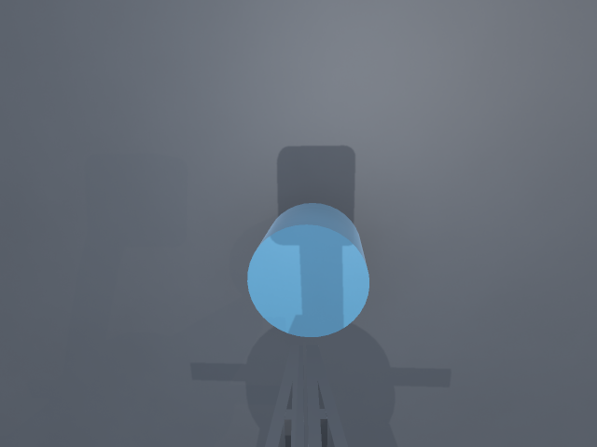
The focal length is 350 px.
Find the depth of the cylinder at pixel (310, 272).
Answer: 5.3 inches
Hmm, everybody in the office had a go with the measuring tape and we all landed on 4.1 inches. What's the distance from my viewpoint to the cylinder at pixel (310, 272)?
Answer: 4.1 inches
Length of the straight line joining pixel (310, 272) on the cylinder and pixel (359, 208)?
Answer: 1.4 inches
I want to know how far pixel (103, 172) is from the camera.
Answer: 5.3 inches
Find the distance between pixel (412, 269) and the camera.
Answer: 5.2 inches
